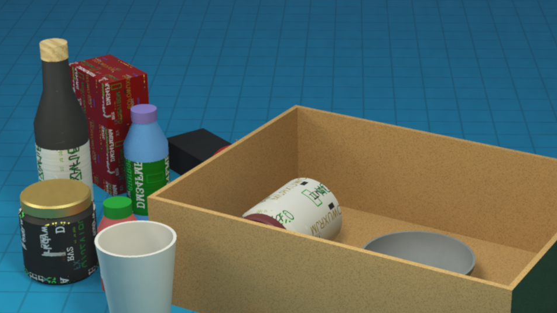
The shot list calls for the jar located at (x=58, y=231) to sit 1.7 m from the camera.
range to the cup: 1.3 m
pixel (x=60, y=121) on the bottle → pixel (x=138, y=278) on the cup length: 0.3 m
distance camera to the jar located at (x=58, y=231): 1.4 m
